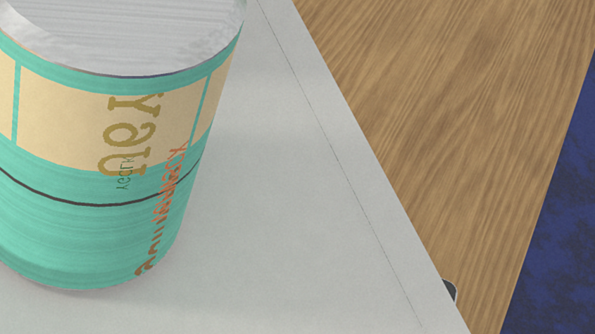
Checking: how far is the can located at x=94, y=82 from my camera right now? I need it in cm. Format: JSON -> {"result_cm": 21.2}
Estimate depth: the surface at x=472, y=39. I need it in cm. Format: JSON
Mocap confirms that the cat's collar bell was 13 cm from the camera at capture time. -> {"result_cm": 102.6}
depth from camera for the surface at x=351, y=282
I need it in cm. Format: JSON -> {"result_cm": 32.4}
